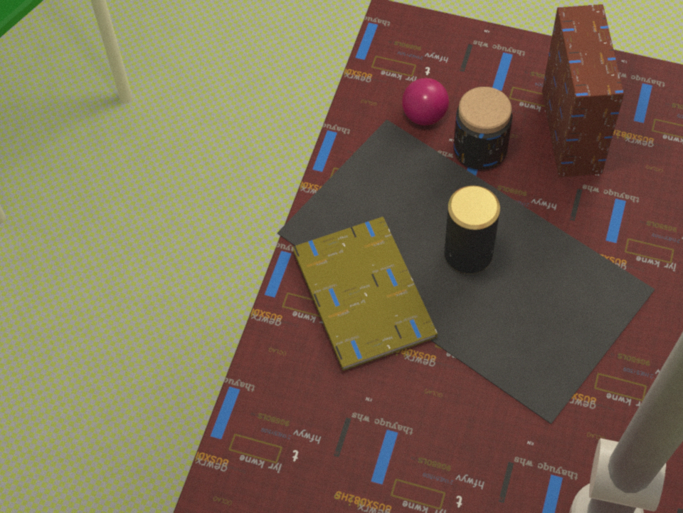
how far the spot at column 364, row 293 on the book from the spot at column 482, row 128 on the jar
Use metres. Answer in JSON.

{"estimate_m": 0.27}

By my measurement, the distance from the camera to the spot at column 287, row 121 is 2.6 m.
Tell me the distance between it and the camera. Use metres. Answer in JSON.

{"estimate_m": 2.6}

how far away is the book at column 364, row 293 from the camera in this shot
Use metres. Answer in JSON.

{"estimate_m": 1.62}

